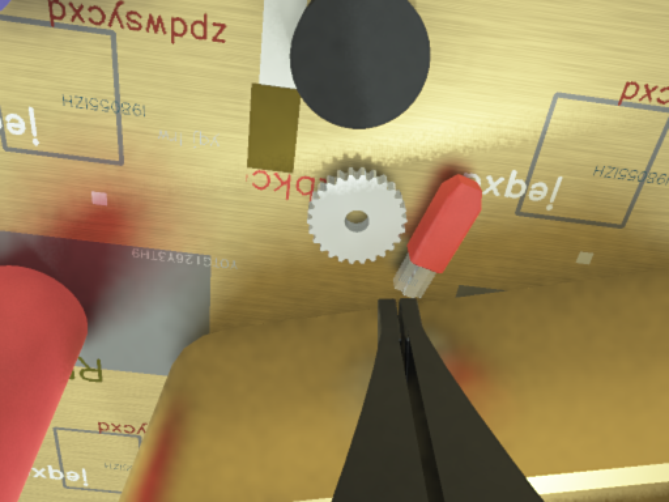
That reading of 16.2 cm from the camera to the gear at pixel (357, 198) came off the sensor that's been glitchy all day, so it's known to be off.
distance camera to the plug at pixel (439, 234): 20 cm
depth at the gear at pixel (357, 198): 20.2 cm
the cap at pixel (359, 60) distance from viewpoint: 16.5 cm
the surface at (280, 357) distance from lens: 21.9 cm
